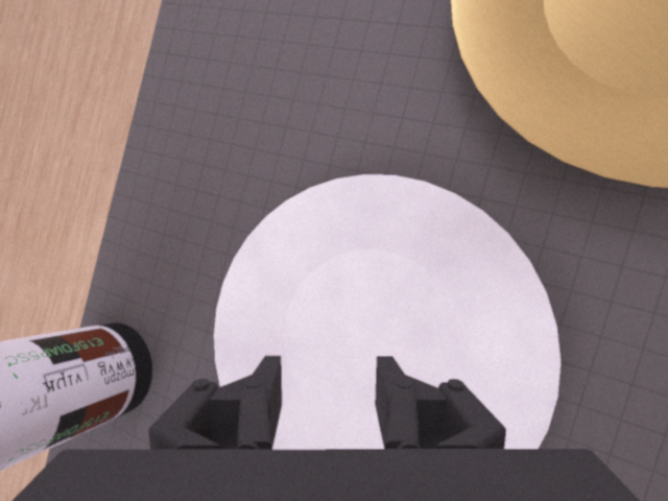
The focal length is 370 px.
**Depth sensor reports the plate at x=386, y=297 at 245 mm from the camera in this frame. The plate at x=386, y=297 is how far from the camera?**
245 mm

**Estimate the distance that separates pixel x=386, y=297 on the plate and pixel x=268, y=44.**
211 mm

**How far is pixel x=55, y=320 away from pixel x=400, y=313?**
1842 mm

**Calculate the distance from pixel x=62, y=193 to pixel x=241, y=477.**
1941 mm

